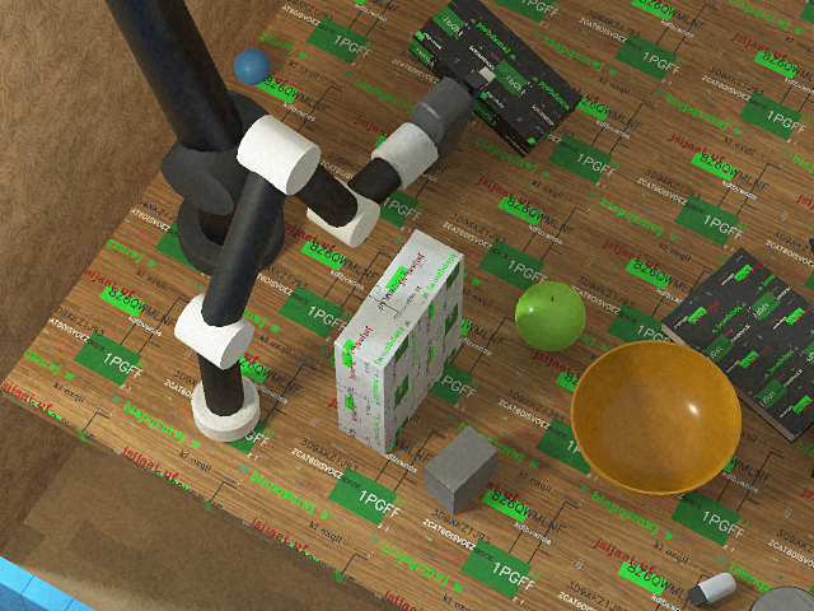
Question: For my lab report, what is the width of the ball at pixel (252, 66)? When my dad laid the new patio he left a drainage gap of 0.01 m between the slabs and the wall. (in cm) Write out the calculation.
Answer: Distance ≈ 271.3 cm
Opposite edges: (234, 66), (270, 66)
Apparent size = 270 − 234 = 36 px
Focal length ≈ 2340 px
Physical size = distance × apparent size / focal length = 271.3 × 36 / 2340 = 4.2 cm
